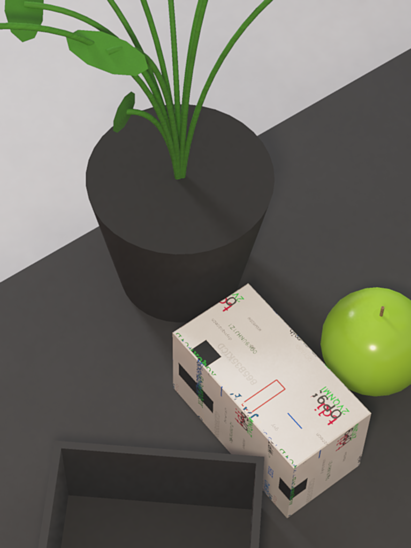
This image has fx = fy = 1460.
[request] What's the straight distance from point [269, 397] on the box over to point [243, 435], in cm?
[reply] ~3.8 centimetres
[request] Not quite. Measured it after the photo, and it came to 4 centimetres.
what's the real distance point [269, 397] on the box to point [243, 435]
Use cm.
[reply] I get 4 centimetres.
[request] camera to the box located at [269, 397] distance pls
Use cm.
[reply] That's 103.2 centimetres.
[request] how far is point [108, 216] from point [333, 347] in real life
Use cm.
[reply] 19.4 centimetres
